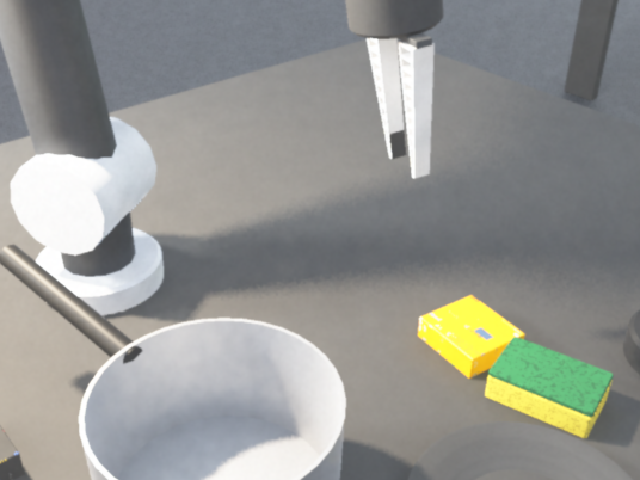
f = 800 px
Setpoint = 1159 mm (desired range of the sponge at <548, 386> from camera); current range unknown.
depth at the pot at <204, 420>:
735 mm
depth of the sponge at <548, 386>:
740 mm
